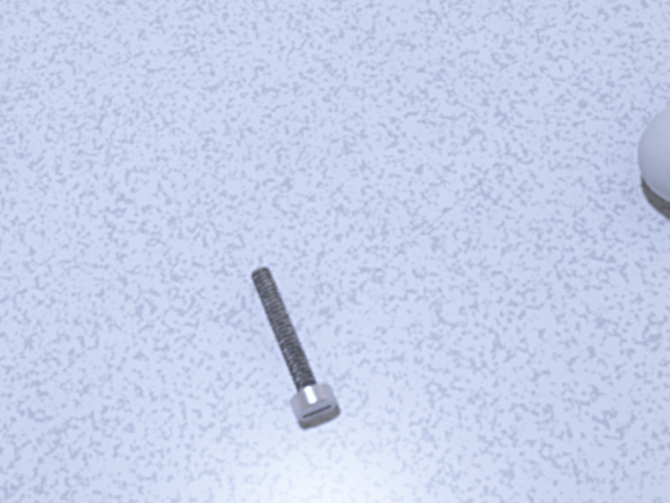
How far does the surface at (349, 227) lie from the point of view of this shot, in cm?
The depth is 27.2 centimeters.
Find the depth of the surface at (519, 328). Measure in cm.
Close to 25.3 centimeters.
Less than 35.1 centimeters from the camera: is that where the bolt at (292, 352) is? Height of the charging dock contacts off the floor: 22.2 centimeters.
yes
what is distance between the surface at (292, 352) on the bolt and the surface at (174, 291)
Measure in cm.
Looks like 4.3 centimeters.
